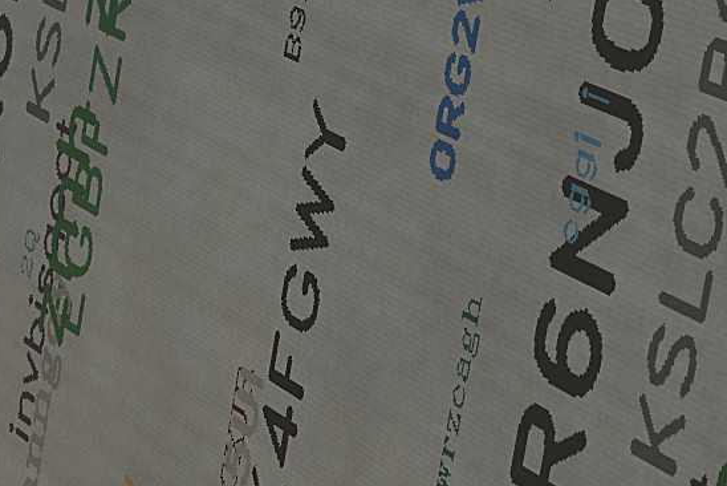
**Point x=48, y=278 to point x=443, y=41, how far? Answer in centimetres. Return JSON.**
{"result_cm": 9.3}

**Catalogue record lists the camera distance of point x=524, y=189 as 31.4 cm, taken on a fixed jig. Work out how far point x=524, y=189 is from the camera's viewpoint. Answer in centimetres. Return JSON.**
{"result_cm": 31.4}

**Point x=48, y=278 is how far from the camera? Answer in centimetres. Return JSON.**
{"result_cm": 40.7}

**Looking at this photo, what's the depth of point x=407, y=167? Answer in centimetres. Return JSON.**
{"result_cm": 33.3}

